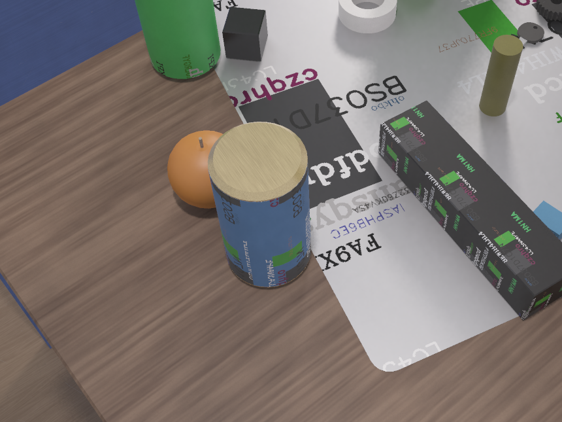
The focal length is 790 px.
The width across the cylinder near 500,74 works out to 2.2 centimetres.
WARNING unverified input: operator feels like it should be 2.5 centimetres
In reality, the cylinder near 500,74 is 2.2 centimetres wide.
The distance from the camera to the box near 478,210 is 59 centimetres.
